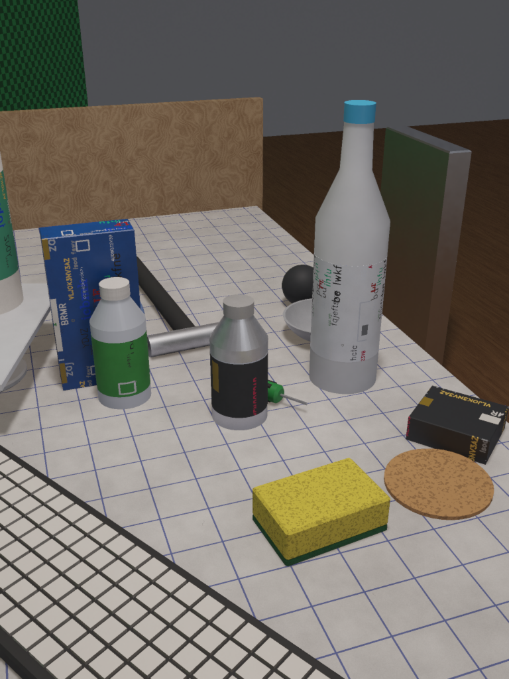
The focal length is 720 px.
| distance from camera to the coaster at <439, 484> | 65 centimeters. |
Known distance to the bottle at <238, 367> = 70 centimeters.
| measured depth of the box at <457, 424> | 70 centimeters. |
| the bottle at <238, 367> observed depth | 70 centimeters. |
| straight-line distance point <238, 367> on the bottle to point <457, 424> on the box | 22 centimeters. |
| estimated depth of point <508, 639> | 51 centimeters. |
